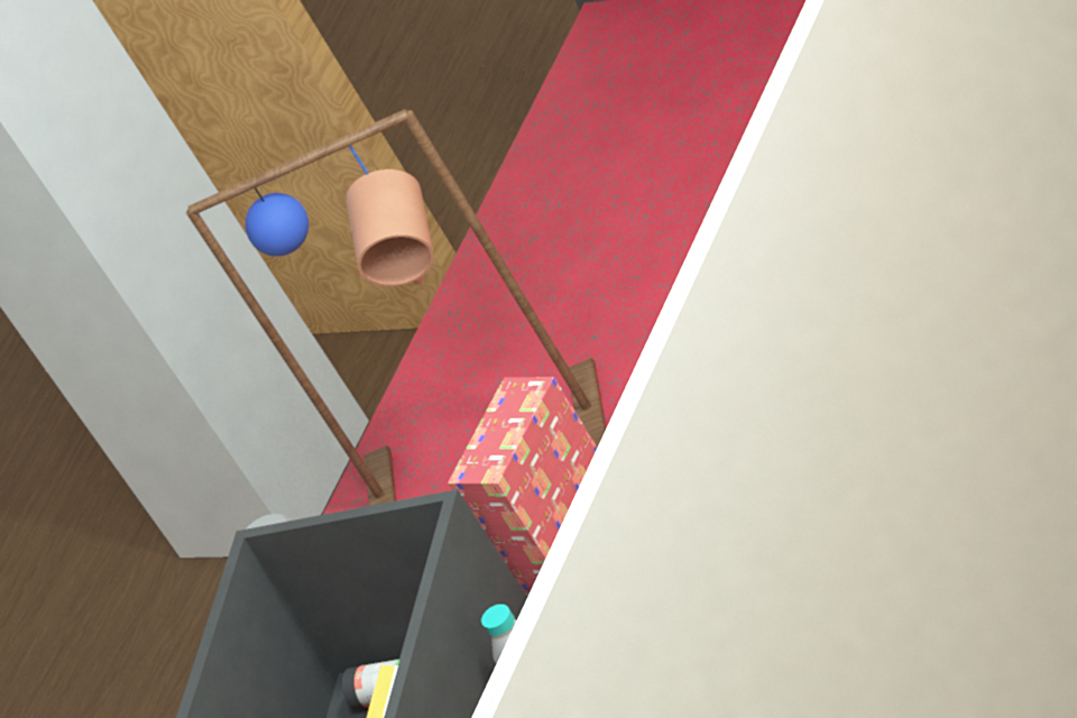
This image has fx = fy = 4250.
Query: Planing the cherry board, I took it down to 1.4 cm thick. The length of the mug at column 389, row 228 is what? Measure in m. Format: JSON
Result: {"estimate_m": 0.12}
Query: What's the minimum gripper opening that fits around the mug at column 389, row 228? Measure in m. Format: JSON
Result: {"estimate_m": 0.08}
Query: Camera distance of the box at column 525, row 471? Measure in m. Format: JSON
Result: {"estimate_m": 4.33}
